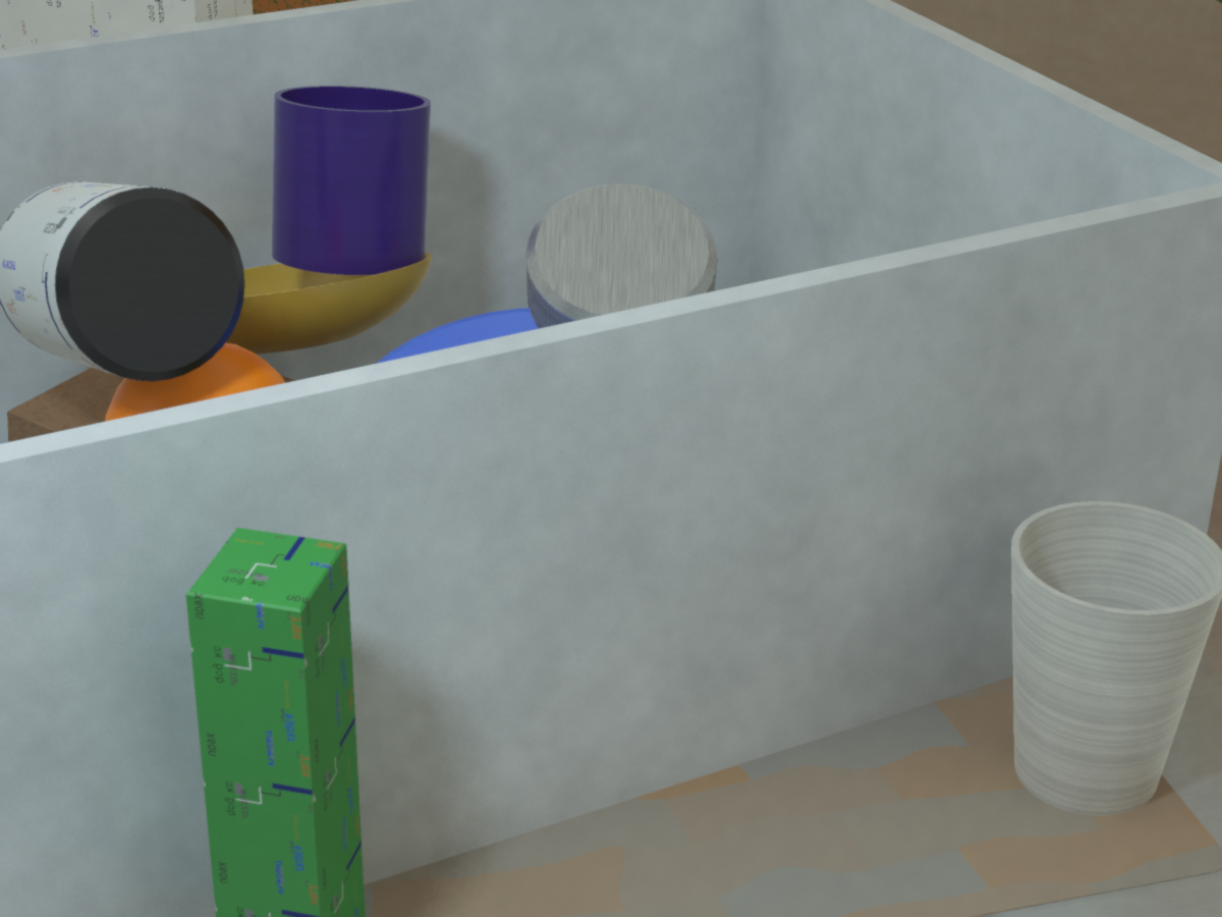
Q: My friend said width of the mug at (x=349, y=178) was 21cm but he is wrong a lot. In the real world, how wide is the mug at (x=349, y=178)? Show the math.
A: Distance from the camera ≈ 103.5 cm
Endpoints: (273, 179), (427, 181)
Span in pixels = √((427 − 273)² + (181 − 179)²) = 154 px
Focal length ≈ 2170 px
Actual span = distance from the camera × span in pixels ÷ focal length = 103.5 × 154 ÷ 2170 = 7.3 cm
